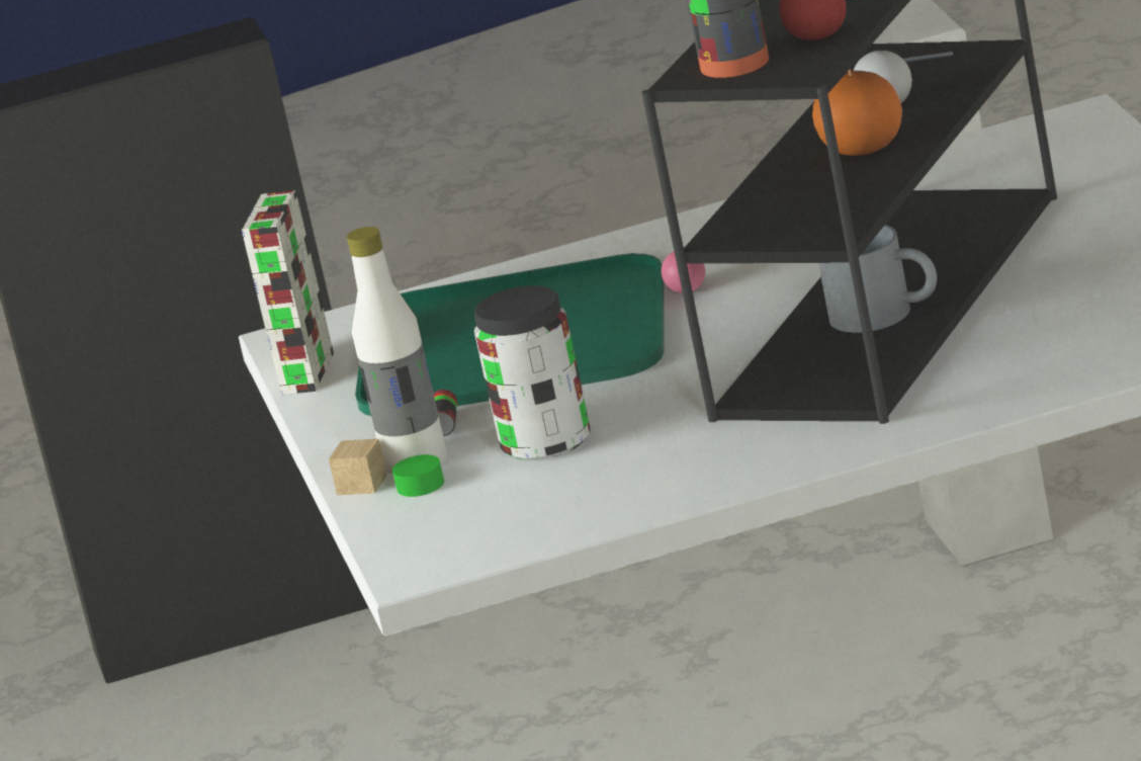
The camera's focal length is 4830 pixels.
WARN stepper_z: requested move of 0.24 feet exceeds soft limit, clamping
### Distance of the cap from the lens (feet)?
14.4

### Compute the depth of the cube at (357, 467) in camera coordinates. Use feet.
14.4

